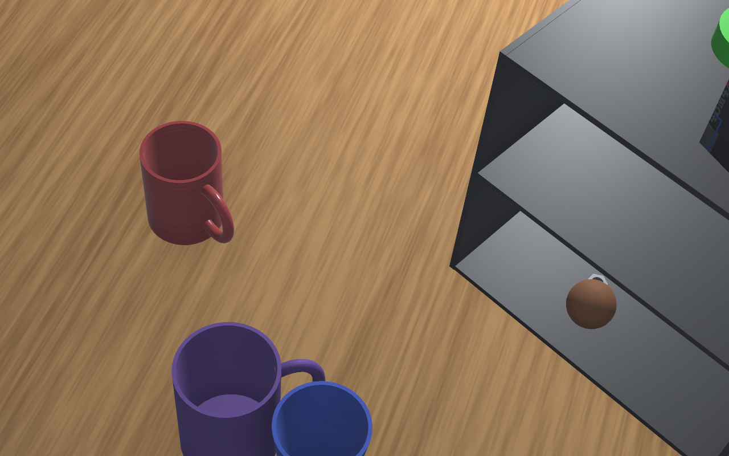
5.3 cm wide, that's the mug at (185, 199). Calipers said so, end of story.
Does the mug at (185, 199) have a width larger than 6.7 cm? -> No
